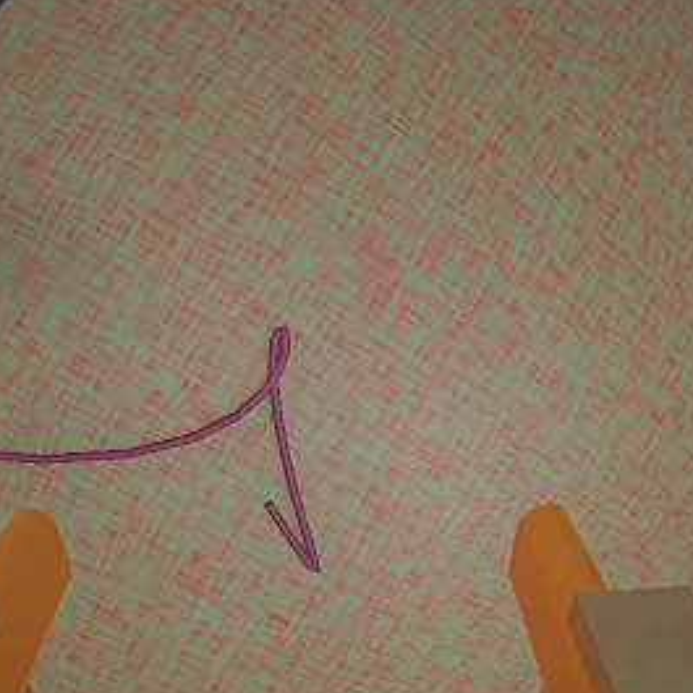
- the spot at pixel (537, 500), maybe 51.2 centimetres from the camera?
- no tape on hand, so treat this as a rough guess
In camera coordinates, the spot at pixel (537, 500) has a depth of 41.5 centimetres.
